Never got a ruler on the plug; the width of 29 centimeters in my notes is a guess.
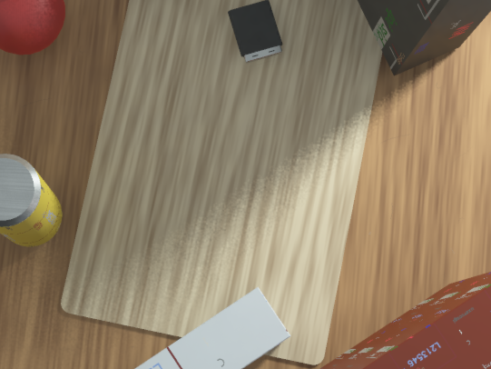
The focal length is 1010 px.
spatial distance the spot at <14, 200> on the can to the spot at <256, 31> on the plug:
27.5 centimeters.
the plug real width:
3.7 centimeters.
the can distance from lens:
72 centimeters.
